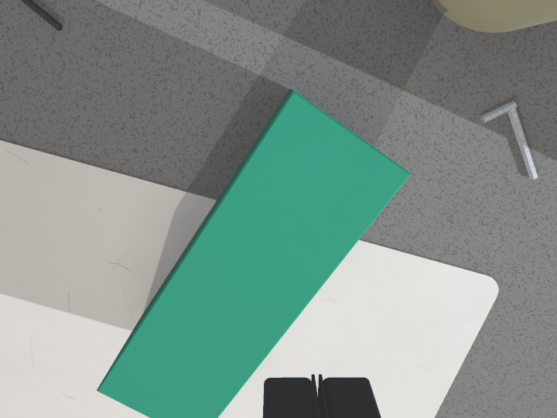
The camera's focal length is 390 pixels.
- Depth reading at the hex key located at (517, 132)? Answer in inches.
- 8.1 inches
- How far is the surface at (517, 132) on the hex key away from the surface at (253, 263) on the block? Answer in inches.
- 6.2 inches
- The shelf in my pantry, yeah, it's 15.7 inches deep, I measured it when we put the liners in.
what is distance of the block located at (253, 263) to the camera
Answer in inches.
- 6.3 inches
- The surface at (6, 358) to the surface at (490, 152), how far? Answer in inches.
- 12.6 inches
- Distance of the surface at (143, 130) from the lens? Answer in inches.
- 8.3 inches
